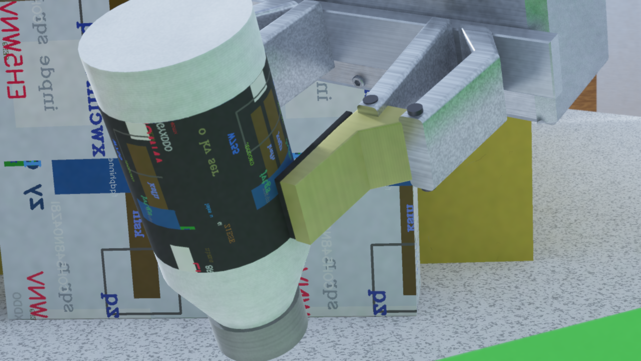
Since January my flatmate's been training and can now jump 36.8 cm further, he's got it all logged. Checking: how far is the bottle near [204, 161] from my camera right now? 27.3 cm
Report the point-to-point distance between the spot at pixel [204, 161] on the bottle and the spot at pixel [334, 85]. 26.5 cm
